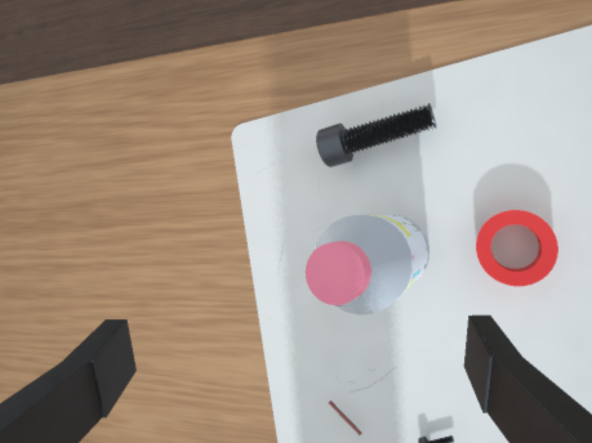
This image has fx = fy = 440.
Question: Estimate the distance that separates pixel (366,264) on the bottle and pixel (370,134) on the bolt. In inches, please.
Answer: I get 5.6 inches.

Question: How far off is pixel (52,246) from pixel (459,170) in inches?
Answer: About 16.4 inches, straight-line.

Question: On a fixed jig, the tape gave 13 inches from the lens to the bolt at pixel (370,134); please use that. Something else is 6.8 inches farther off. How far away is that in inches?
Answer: It works out to 19.8 inches.

